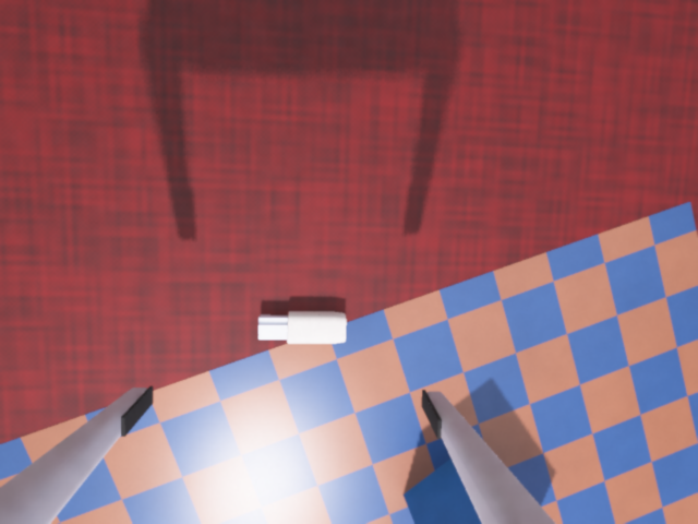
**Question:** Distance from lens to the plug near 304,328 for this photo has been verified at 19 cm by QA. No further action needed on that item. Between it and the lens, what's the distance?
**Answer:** 19 cm

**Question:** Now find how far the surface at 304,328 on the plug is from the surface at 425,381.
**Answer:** 6.4 cm

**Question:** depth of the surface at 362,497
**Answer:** 21.3 cm

